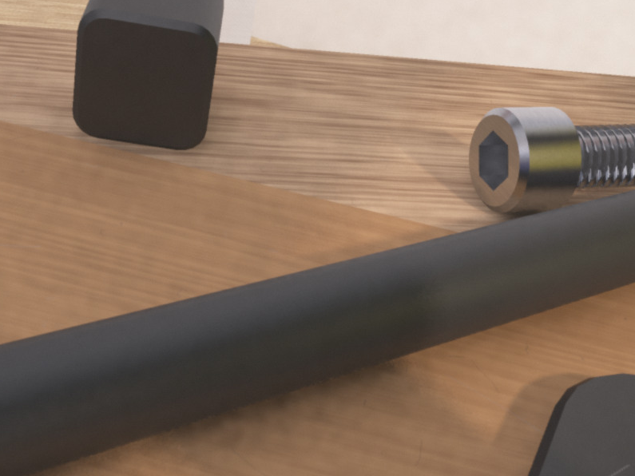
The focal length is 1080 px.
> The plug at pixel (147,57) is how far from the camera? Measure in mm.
302 mm
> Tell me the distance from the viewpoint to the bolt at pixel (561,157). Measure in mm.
309 mm
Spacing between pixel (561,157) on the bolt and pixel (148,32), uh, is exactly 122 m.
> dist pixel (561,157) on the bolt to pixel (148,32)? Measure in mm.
It looks closer to 122 mm, so I'd double-check that 122 m.
